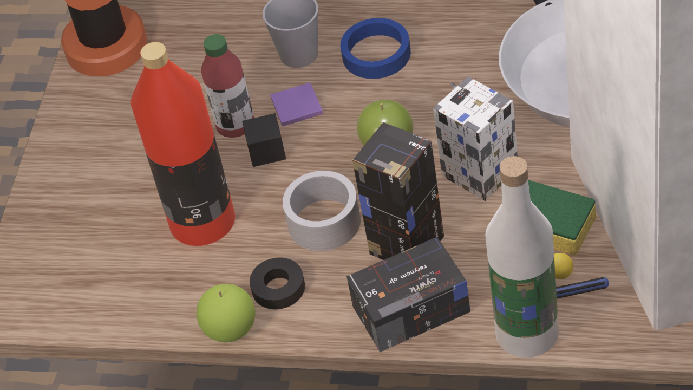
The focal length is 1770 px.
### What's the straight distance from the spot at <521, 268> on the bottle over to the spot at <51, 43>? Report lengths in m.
2.16 metres.

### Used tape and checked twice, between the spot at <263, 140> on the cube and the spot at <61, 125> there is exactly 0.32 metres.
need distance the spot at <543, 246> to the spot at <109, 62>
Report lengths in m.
0.81 metres.

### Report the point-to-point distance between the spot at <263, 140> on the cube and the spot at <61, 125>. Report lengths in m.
0.32 metres.

